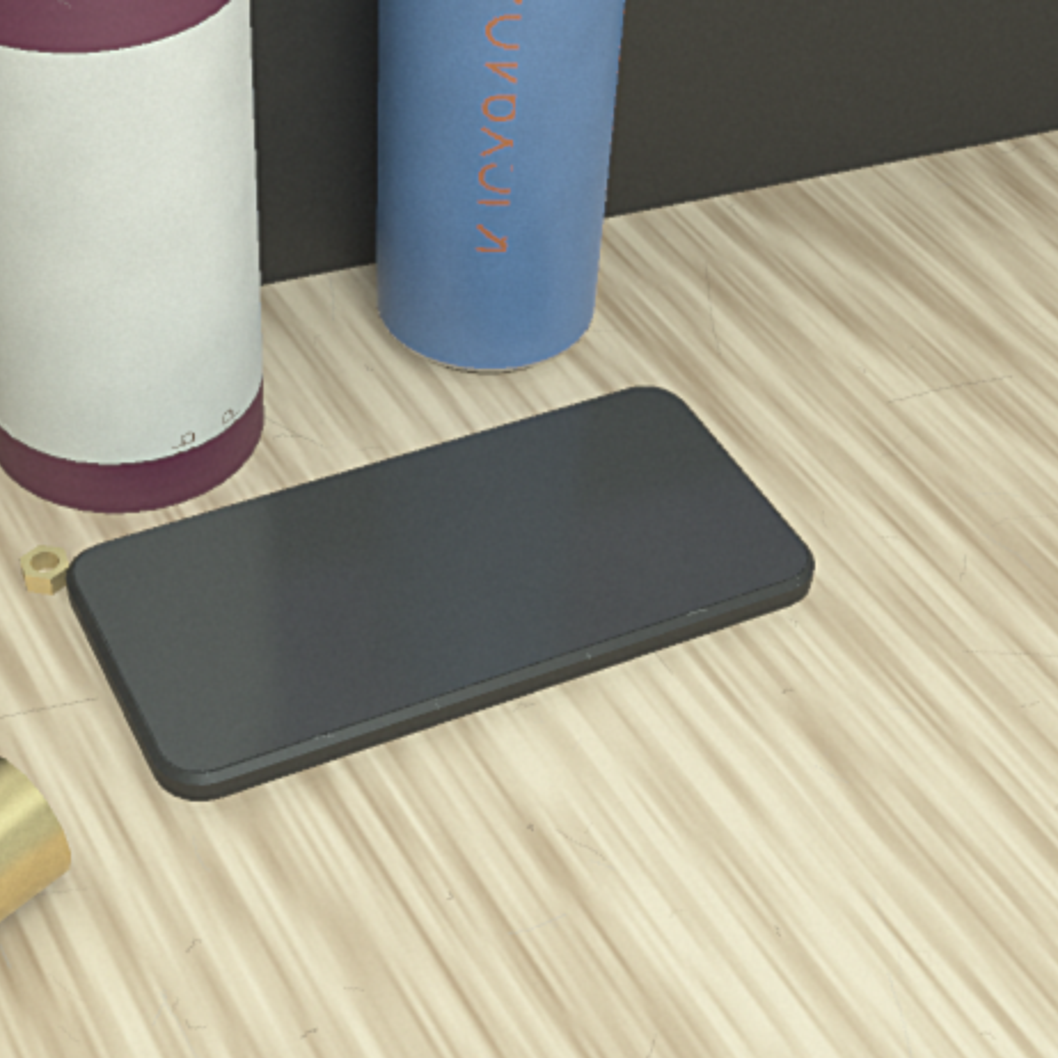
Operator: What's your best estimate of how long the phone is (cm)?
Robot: Maybe 14.9 cm.
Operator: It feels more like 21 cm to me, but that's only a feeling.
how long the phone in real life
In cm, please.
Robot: Estimated 14.9 cm.
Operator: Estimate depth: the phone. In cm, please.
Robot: Maybe 44.8 cm.
